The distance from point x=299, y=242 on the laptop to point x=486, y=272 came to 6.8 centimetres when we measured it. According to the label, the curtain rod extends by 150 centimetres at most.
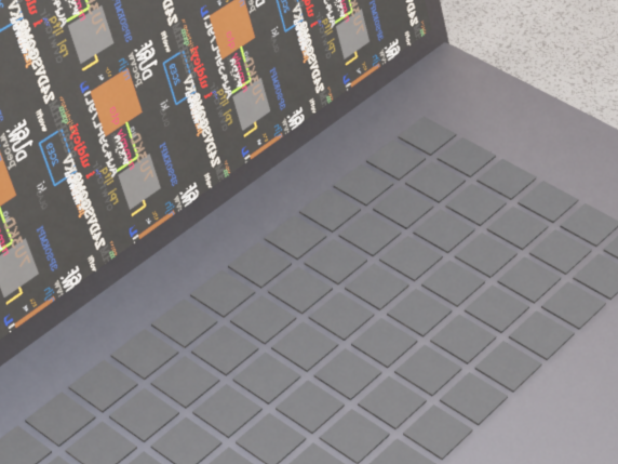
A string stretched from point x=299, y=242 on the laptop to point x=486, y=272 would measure 6.8 centimetres.
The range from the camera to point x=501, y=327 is 60.1 centimetres.
